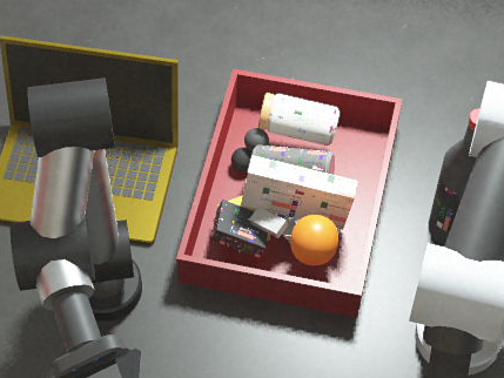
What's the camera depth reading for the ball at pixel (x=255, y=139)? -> 2.09 meters
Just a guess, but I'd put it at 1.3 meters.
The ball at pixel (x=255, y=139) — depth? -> 2.09 meters
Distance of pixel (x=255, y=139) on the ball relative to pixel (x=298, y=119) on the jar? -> 0.08 meters
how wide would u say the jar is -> 0.06 meters
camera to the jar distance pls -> 2.06 meters
